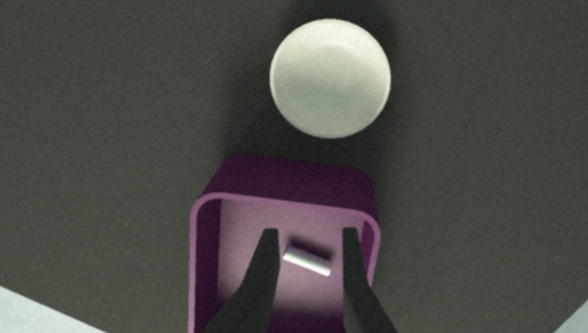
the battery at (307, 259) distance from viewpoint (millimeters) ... 433
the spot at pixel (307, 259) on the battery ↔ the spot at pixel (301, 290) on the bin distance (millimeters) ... 52
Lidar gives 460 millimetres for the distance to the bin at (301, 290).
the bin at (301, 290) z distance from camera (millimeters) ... 460
